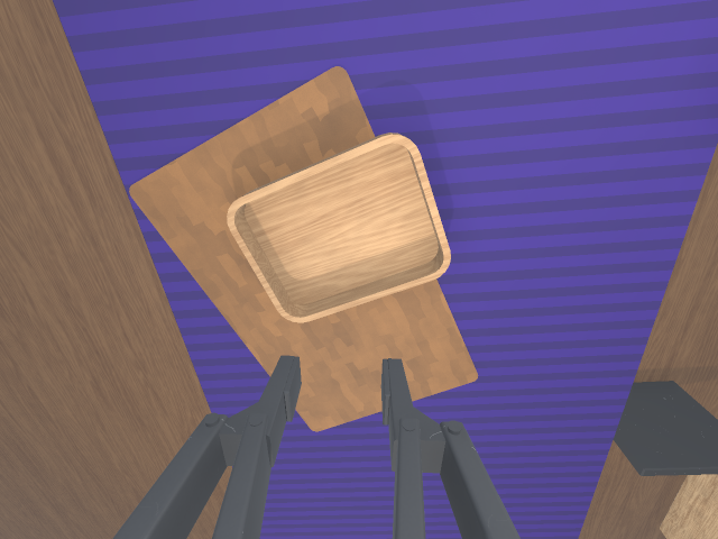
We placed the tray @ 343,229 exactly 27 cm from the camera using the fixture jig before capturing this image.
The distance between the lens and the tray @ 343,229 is 27 cm.
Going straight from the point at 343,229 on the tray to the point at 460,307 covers 13 cm.
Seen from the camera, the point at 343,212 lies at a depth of 26.4 cm.
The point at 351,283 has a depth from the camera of 29.1 cm.
